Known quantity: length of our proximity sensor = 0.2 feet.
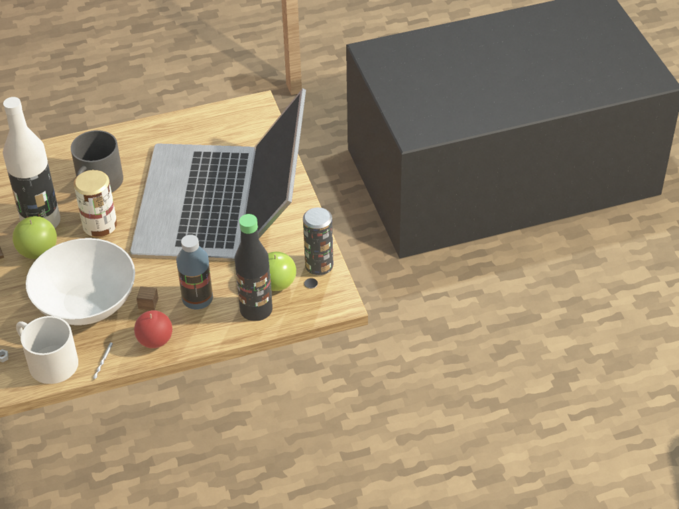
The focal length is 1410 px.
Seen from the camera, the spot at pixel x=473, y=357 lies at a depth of 11.7 feet.
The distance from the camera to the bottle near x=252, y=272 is 8.1 feet.
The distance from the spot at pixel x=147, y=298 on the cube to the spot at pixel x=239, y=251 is 0.7 feet.
